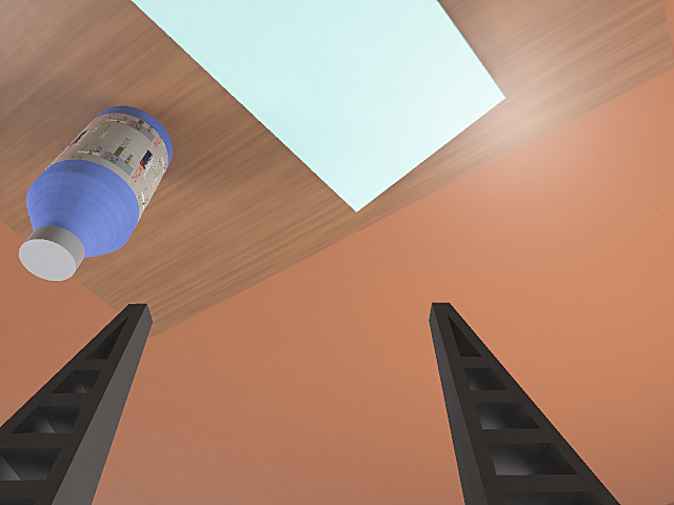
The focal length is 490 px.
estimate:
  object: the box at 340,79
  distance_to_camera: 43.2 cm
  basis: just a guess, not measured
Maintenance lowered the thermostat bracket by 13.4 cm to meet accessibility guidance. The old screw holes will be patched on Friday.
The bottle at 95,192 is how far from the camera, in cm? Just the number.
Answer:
29.3
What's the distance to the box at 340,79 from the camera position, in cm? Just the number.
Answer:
34.4
